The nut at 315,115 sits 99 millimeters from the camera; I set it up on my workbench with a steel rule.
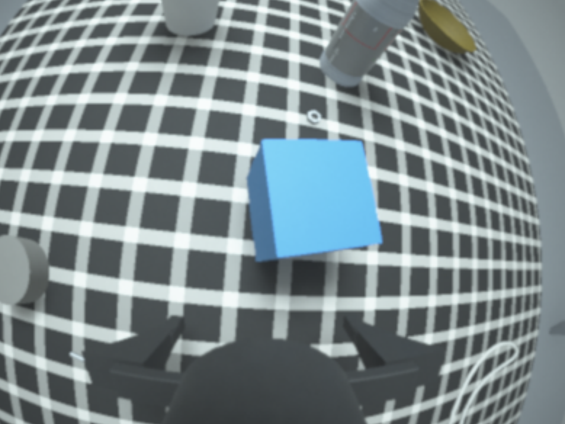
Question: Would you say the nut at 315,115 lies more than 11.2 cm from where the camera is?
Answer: no

